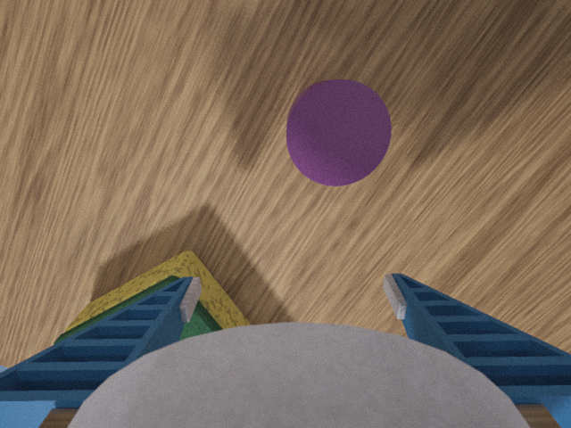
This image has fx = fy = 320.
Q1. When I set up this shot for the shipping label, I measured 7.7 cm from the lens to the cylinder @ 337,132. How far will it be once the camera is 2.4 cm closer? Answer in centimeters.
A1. 5.3 cm

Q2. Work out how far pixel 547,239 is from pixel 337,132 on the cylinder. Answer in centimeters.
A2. 8.6 cm

